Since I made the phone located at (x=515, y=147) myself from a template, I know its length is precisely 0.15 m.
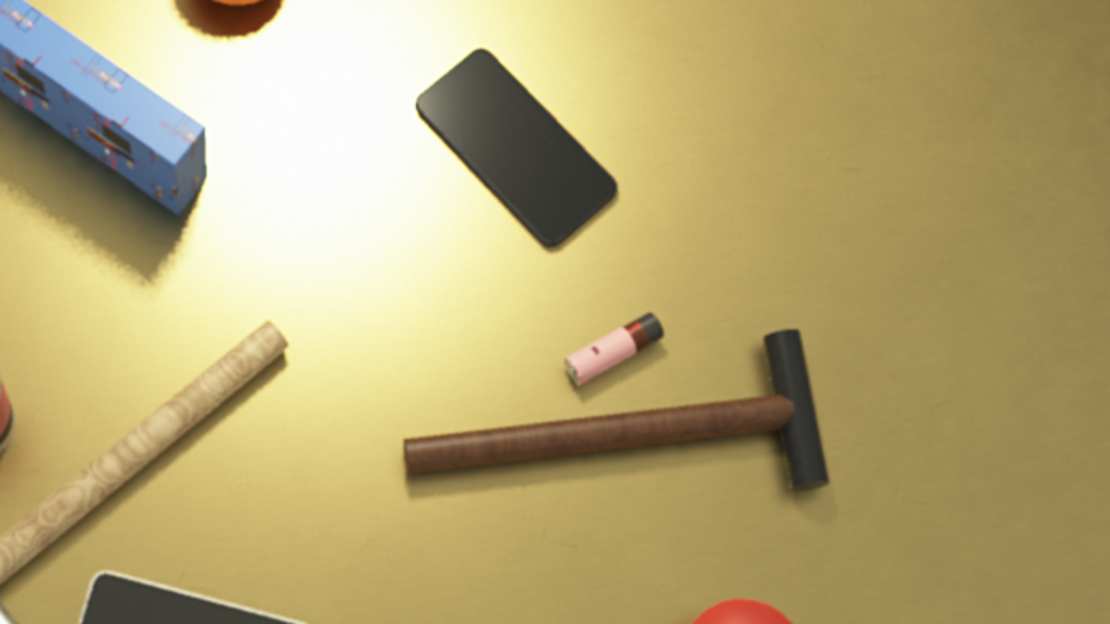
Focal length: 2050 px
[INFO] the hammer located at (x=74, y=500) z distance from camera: 1.38 m.
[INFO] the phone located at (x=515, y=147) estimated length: 0.15 m.
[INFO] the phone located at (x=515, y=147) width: 0.07 m.
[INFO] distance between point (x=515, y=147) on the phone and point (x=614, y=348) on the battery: 0.17 m.
